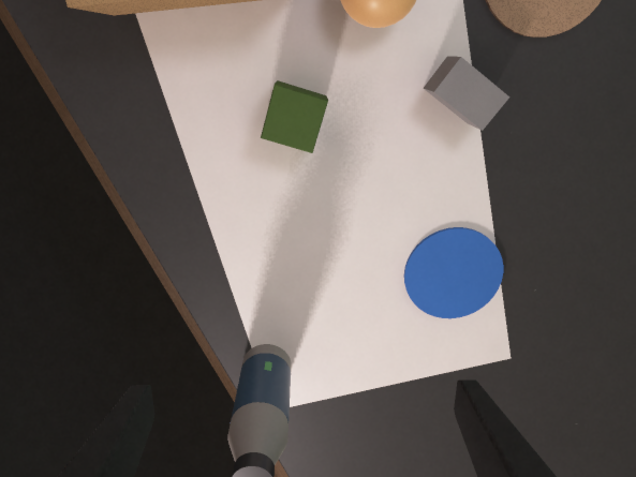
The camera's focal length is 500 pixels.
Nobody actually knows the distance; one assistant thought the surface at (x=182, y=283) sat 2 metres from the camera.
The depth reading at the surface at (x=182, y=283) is 0.46 metres.
